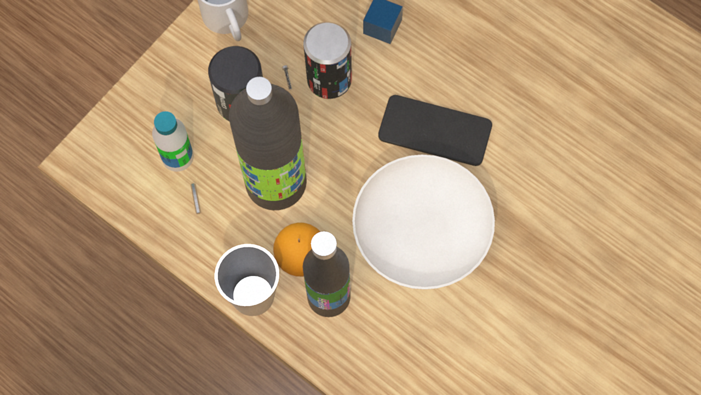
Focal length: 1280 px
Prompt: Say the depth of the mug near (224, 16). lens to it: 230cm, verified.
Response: 230cm

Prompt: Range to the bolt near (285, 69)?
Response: 233cm

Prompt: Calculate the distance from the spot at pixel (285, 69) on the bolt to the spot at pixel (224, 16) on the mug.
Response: 15cm

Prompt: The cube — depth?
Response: 231cm

